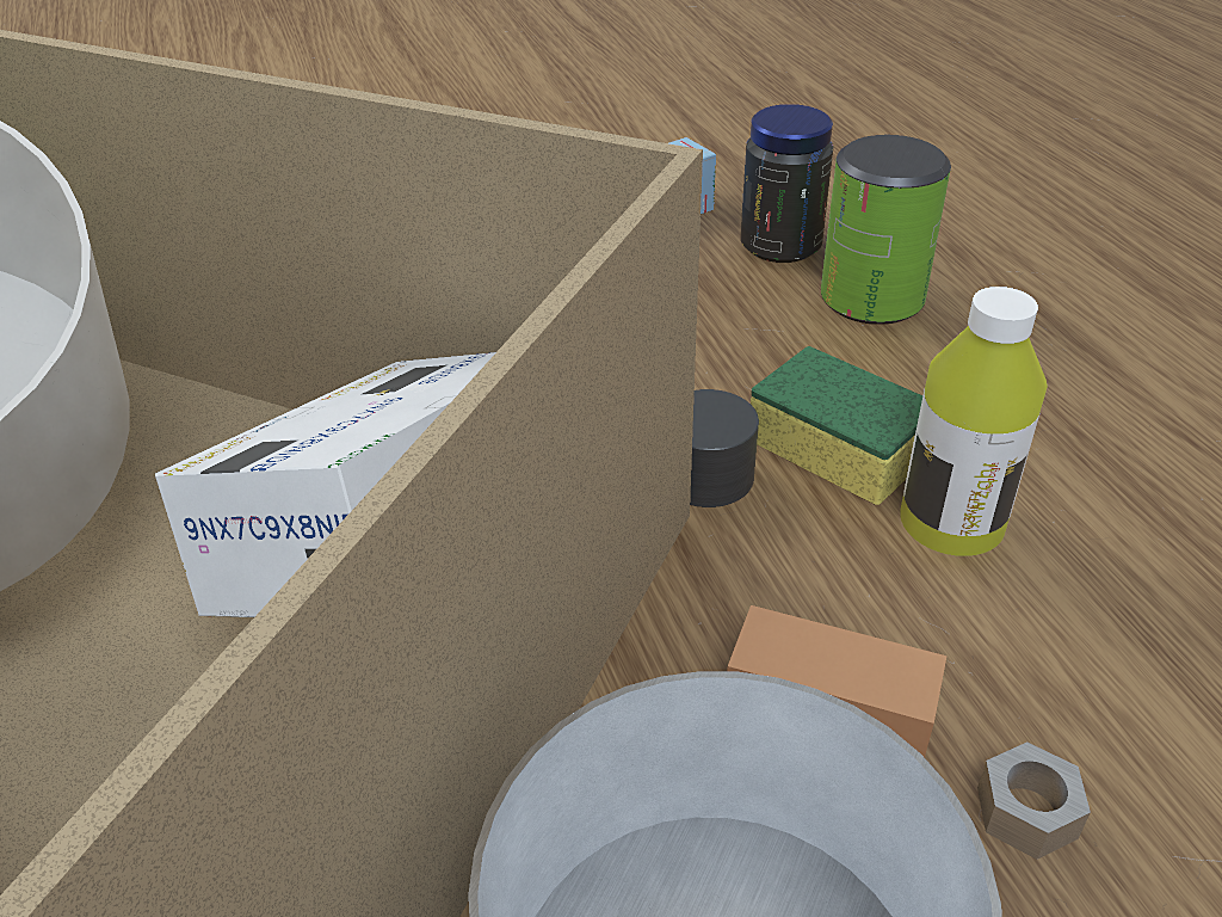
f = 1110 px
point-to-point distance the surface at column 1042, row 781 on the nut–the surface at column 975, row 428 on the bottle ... 16.8 cm
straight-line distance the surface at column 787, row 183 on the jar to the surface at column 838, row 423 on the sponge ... 24.3 cm
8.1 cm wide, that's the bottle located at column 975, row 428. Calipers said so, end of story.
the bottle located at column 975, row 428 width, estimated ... 8.1 cm
